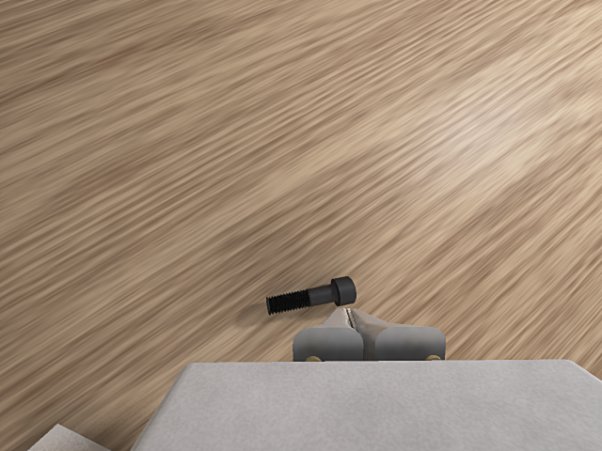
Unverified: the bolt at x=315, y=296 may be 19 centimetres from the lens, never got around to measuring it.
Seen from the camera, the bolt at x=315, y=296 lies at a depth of 18 centimetres.
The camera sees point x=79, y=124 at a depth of 17.7 centimetres.
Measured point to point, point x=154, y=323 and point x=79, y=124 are 13.4 centimetres apart.
